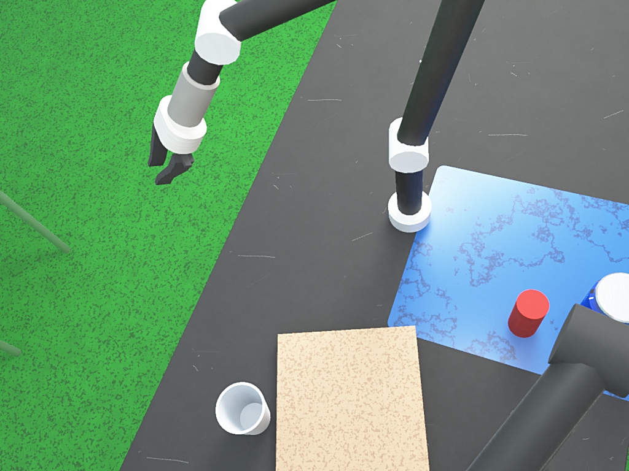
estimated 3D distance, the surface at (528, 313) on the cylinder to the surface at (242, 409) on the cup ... 42.7 cm.
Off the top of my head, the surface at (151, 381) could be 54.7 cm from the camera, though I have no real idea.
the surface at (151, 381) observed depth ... 180.5 cm.
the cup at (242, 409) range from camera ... 86.1 cm.
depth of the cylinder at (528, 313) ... 77.9 cm.
